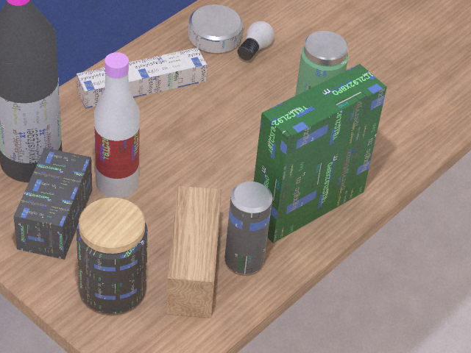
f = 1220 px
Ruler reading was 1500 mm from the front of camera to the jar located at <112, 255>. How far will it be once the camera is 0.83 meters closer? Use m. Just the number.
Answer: 0.67
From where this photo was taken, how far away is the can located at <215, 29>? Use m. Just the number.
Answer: 1.93
